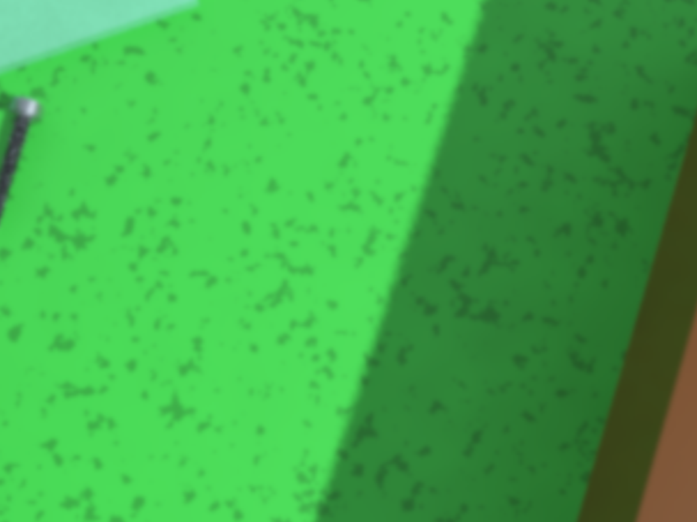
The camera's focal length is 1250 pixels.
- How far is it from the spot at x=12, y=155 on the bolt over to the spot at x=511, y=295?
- They're about 9.1 centimetres apart.
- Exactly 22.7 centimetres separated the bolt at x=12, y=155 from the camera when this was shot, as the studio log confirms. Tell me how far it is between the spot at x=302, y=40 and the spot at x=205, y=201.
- It comes to 3.5 centimetres.
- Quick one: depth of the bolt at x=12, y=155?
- From what you told me, 22.7 centimetres.
